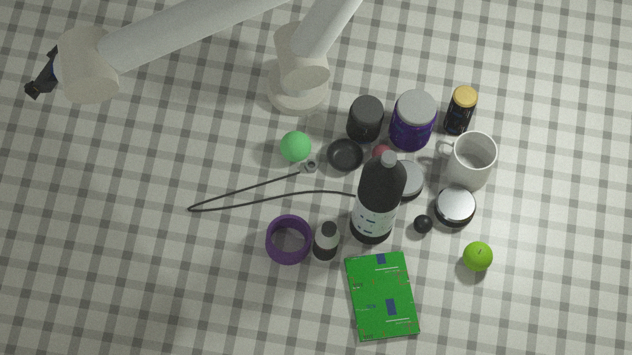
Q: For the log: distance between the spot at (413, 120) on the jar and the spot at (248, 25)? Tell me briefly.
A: Just about 46 centimetres.
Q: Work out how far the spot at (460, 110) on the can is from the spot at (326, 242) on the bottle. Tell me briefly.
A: About 41 centimetres.
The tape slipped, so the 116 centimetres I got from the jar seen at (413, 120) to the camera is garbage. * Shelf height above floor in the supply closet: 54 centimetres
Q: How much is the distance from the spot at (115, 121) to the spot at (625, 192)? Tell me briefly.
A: It's about 109 centimetres.
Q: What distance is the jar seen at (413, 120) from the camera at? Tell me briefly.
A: Depth: 302 centimetres.
